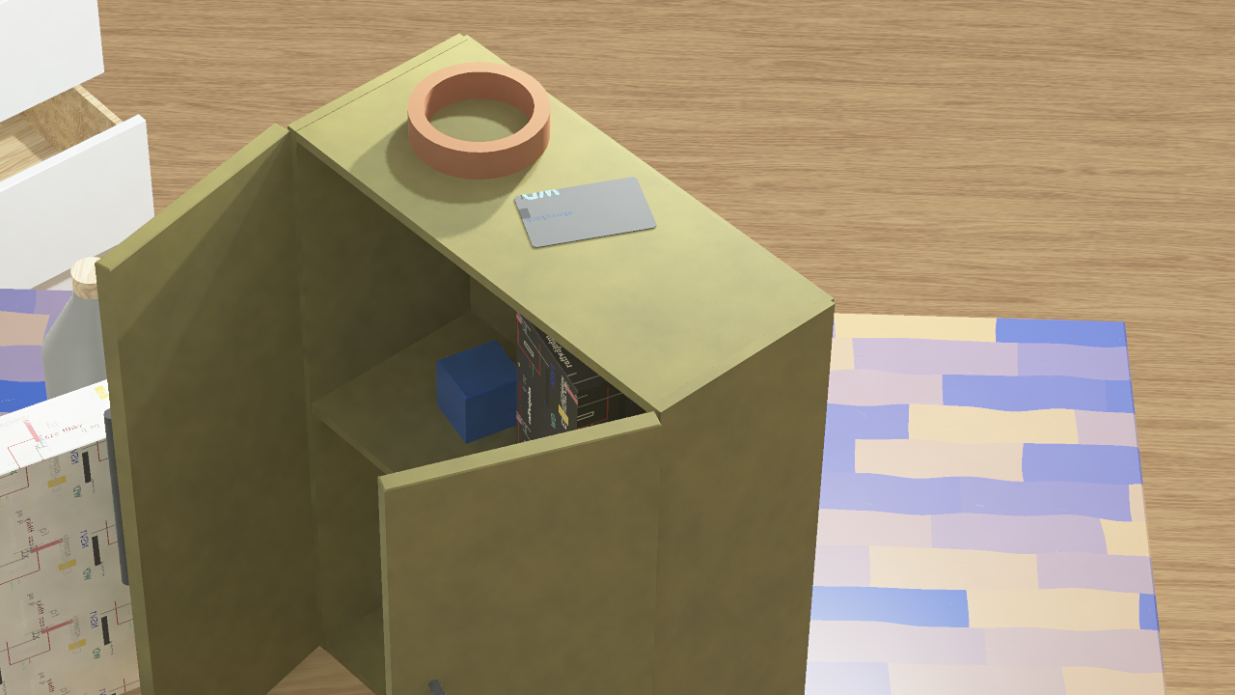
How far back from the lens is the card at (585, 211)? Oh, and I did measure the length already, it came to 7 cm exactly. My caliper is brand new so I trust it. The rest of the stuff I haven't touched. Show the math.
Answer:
Actual size ~ 7.0 cm (your figure)
Edge pixels: (523, 222), (647, 201)
Size in the image = sqrt((647 - 523)**2 + (222 - 201)**2) = 126 px
Focal length ~ 3650 px
Depth = focal length * actual size / size in the image = 3650 * 7.0 / 126 = 202.8 cm
